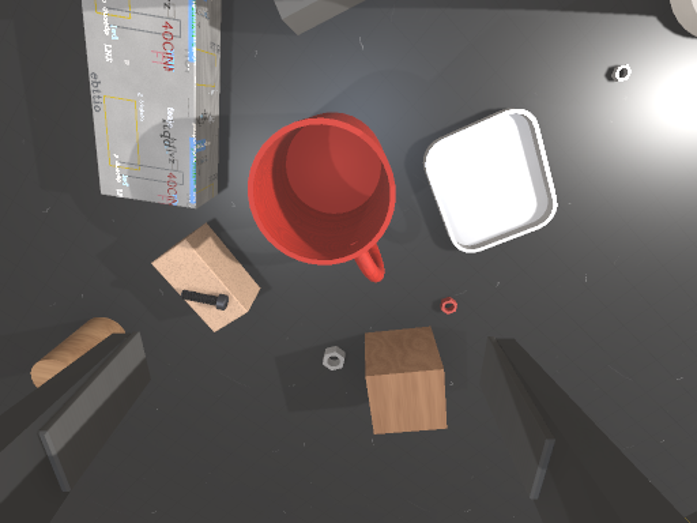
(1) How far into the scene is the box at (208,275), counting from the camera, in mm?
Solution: 297 mm.
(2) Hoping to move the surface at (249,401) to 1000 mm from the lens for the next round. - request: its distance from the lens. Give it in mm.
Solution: Close to 401 mm.
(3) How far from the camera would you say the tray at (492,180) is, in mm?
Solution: Around 303 mm.
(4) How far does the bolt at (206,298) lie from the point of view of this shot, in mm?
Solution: About 294 mm.
